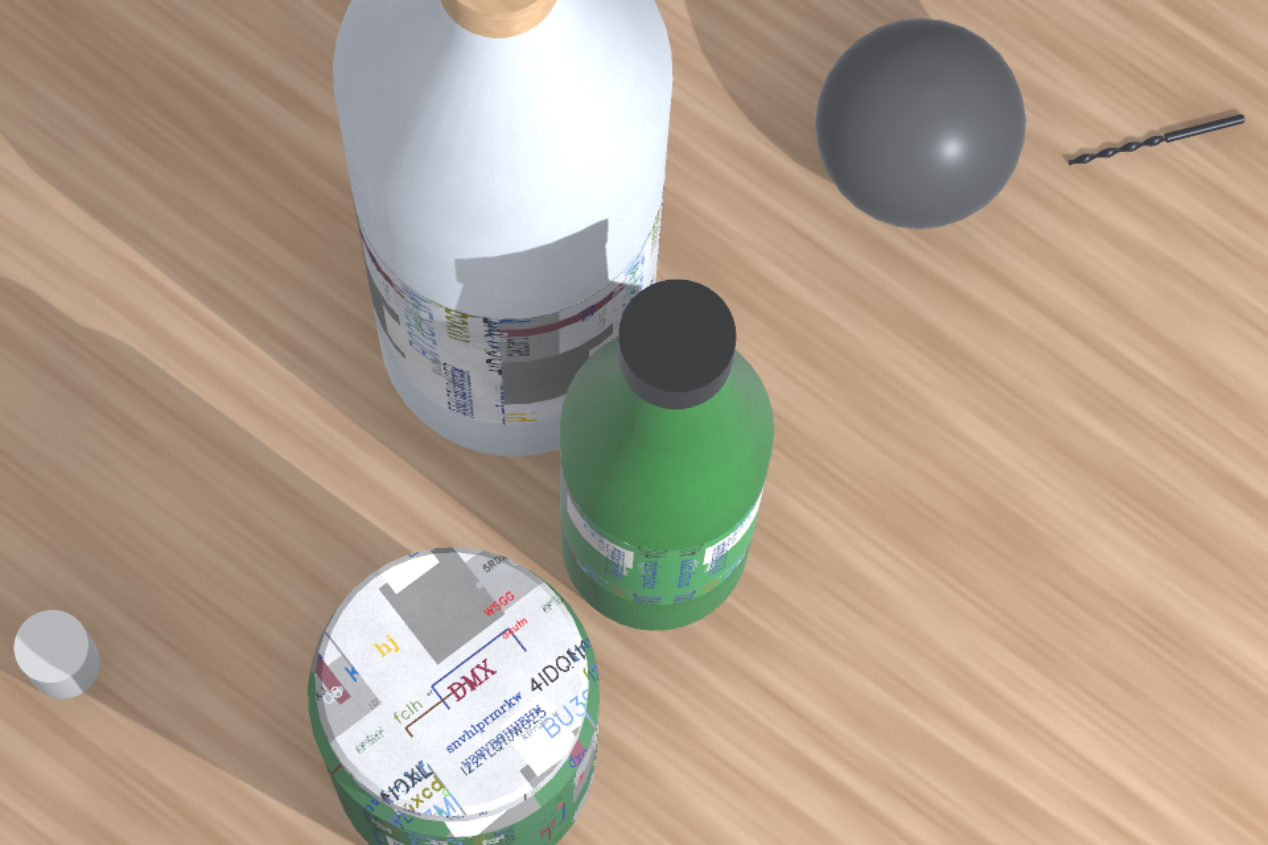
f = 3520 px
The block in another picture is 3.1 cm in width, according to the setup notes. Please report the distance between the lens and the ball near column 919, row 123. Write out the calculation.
Actual span ≈ 6.6 cm
Edge pixels: (846, 197), (994, 49)
Apparent span = √((994 - 846)² + (197 - 49)²) = 209 px
Depth = focal length × actual span / apparent span = 3520 × 6.6 / 209 = 111.2 cm
